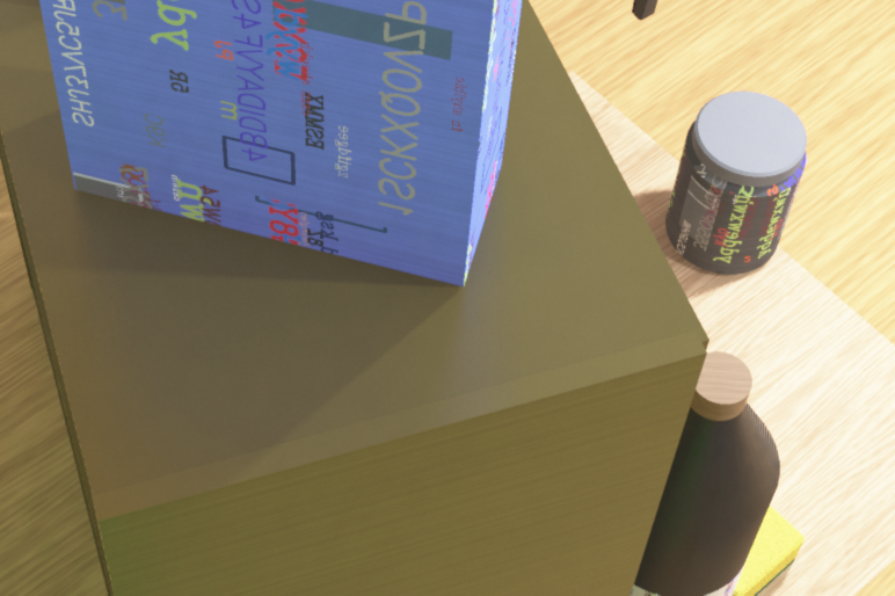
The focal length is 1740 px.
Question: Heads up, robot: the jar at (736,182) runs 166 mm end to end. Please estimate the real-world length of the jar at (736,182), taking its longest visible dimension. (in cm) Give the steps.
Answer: Actual size ≈ 16.6 cm (as stated)
Answer: 16.6 cm
